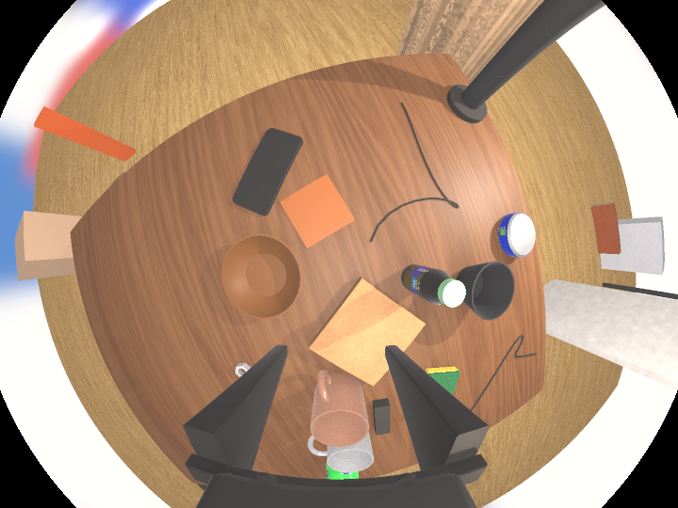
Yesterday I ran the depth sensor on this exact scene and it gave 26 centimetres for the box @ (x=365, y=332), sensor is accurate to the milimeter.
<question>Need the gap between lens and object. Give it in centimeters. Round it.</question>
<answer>26 centimetres</answer>
